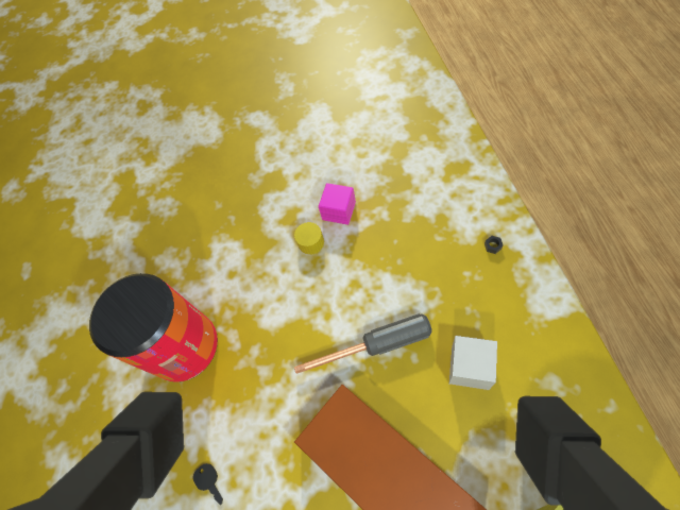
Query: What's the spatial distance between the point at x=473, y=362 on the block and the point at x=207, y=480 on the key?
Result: I'd say 262 mm.
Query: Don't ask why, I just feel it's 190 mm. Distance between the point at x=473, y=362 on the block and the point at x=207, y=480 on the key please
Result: 262 mm or so.
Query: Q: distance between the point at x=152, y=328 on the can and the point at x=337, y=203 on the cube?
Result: 226 mm
